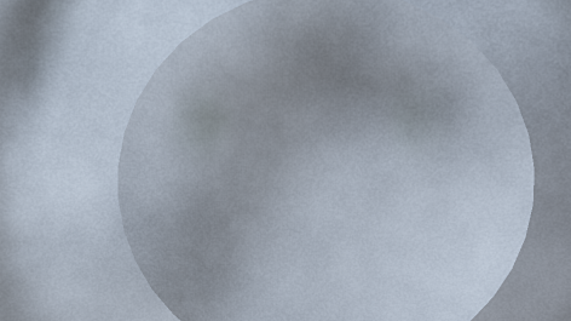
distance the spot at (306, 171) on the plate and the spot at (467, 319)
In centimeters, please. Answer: 7.2 centimetres
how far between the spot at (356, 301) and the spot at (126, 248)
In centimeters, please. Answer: 7.5 centimetres
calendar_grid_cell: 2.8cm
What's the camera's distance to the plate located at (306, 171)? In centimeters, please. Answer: 19.7 centimetres
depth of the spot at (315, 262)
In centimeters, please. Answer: 20.7 centimetres
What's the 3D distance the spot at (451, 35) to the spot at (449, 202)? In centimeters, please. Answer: 5 centimetres
